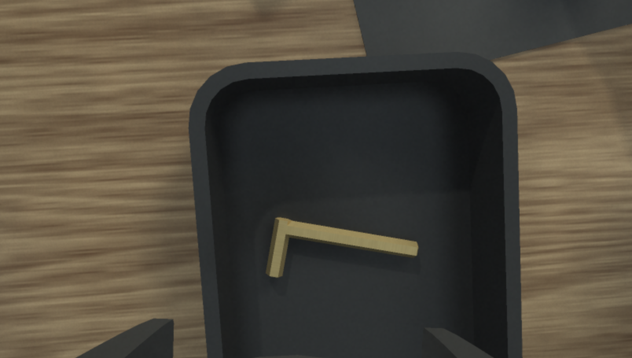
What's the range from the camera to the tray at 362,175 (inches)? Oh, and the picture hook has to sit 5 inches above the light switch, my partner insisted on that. 8 inches.
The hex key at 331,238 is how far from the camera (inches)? 7.8 inches.
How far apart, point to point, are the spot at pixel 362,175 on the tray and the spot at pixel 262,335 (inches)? 3.8 inches.
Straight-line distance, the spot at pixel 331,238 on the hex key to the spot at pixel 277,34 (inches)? 4.1 inches.
